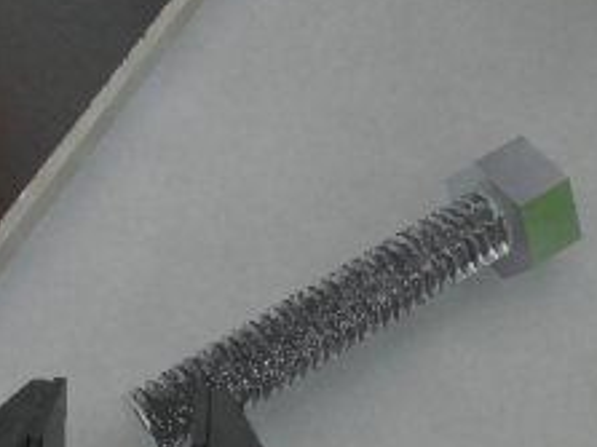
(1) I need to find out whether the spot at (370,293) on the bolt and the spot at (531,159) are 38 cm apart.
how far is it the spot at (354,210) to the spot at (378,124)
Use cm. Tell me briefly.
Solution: I'd say 2 cm.
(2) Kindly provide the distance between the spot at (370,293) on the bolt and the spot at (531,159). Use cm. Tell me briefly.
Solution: Approximately 3.3 cm.
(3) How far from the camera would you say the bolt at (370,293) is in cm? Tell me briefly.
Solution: Maybe 17.3 cm.
